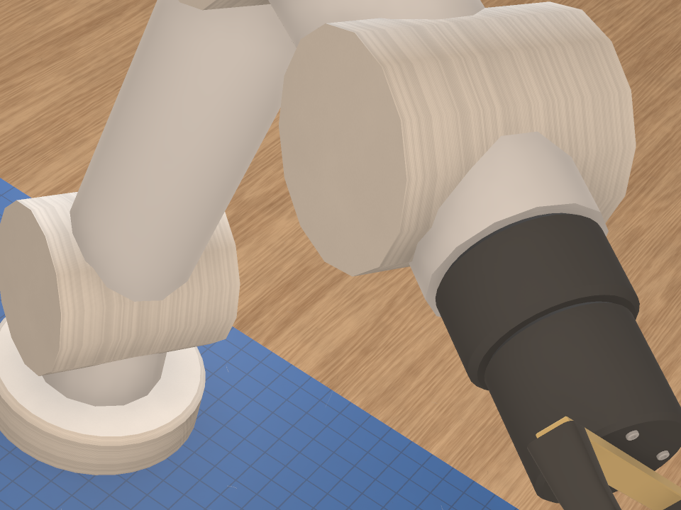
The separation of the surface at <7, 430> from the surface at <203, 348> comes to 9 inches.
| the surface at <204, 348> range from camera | 67 inches. |
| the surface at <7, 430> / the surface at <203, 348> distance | 9 inches. |
